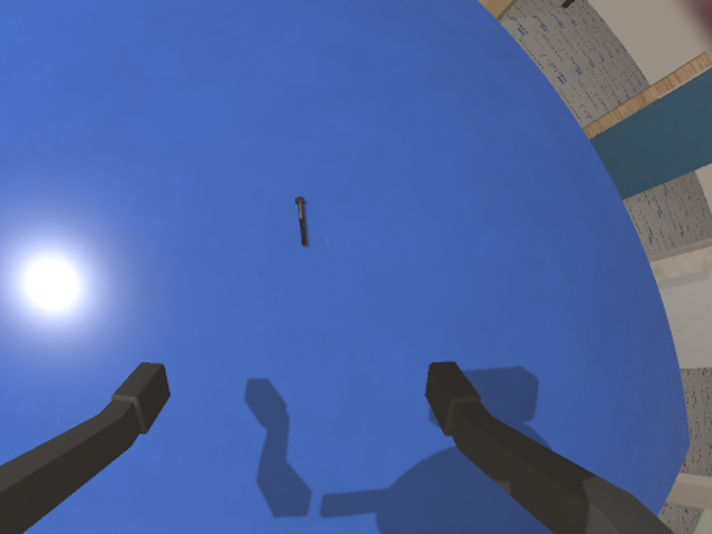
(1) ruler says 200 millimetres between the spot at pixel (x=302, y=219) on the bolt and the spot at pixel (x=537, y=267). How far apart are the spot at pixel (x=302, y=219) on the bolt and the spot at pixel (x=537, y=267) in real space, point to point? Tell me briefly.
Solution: It's 200 millimetres, as stated.
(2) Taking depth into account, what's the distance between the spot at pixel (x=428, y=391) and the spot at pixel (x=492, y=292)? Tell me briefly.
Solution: 155 millimetres
